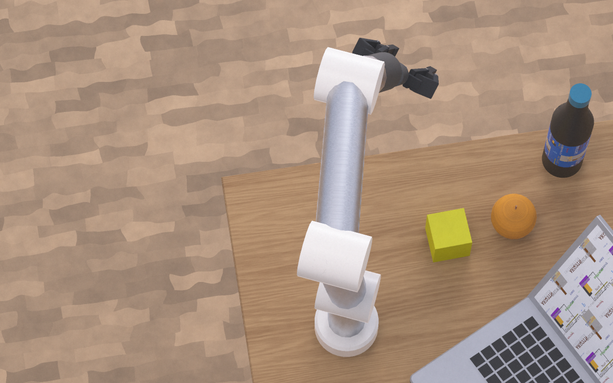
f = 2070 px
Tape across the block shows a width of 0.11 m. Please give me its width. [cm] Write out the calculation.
True size = 11.0 cm (your figure)
Answer: 11.0 cm
